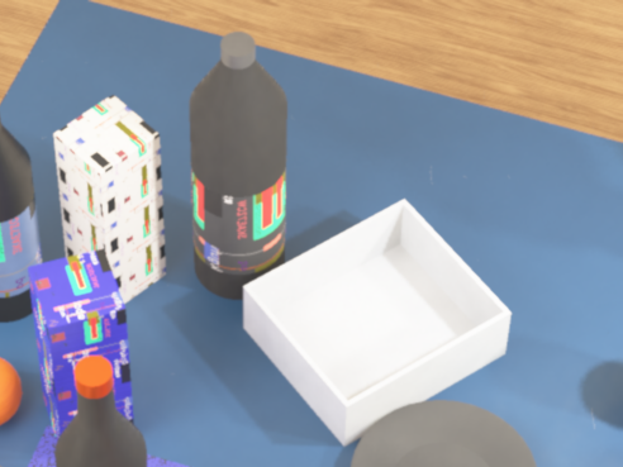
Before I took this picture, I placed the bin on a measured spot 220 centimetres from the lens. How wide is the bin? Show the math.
Depth = 220.0 cm (your figure)
Edge pixels: (283, 372), (466, 267)
Apparent size = sqrt((466 - 283)^2 + (372 - 267)^2) = 211 px
Focal length: about 2400 px
Physical size = depth * apparent size / focal length = 220.0 * 211 / 2400 = 19.3 cm
